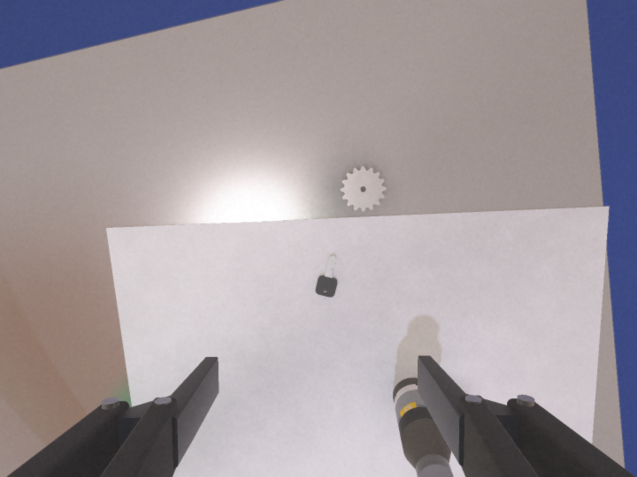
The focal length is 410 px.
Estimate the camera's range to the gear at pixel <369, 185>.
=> 431 mm
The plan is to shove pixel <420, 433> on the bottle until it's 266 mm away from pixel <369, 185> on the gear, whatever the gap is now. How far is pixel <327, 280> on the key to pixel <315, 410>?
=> 162 mm
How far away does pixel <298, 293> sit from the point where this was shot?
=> 465 mm
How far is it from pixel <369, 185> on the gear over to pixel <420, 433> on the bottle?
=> 244 mm
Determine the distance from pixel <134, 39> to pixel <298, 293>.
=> 320 mm
